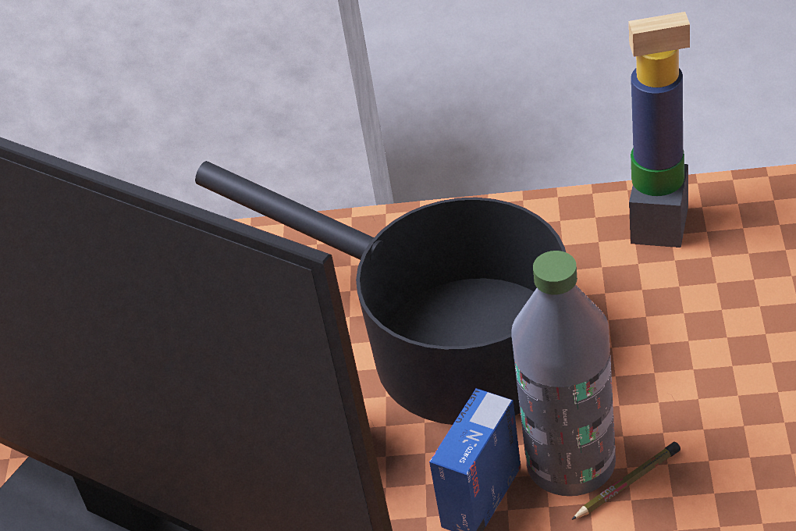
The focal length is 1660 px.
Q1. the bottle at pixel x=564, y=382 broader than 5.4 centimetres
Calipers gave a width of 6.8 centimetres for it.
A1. Yes.

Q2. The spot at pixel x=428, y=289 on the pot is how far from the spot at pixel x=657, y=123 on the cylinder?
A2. About 24.4 centimetres.

